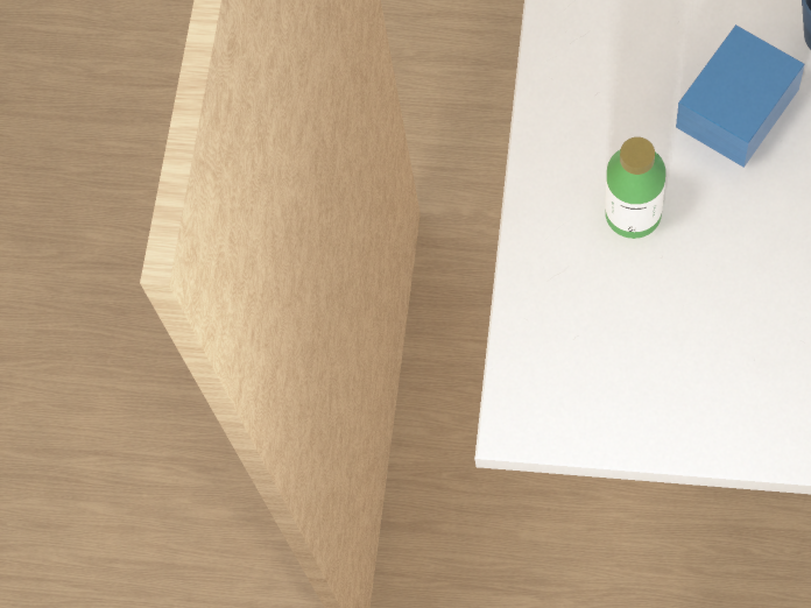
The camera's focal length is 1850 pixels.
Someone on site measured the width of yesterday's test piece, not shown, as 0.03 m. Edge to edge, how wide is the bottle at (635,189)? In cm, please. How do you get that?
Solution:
Depth ≈ 161.5 cm
Endpoints: (606, 185), (663, 190)
Apparent size = √((663 - 606)² + (190 - 185)²) = 57 px
Physical size = depth × apparent size / focal length = 161.5 × 57 / 1850 = 5.0 cm
